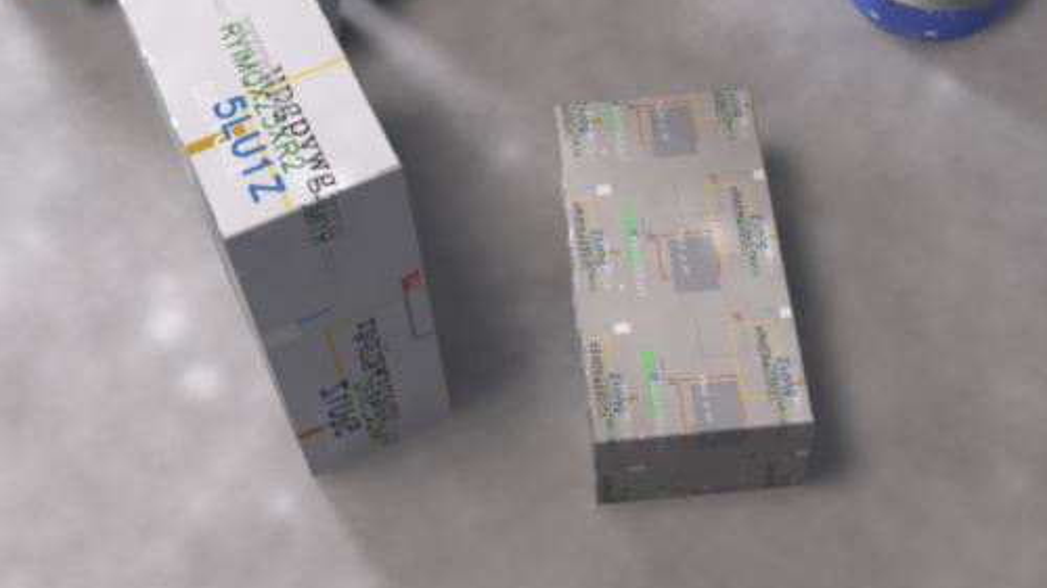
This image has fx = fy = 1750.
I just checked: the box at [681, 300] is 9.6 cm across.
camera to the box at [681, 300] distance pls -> approx. 78.9 cm
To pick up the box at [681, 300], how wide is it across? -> 9.6 cm
